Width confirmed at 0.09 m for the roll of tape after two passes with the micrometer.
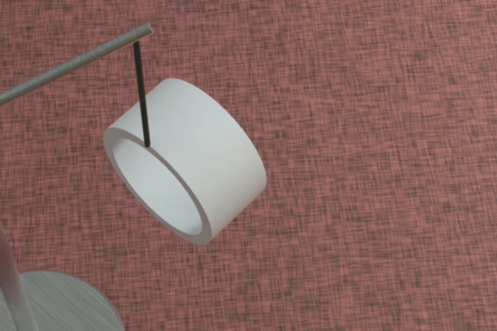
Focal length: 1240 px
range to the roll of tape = 0.71 m
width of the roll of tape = 0.09 m
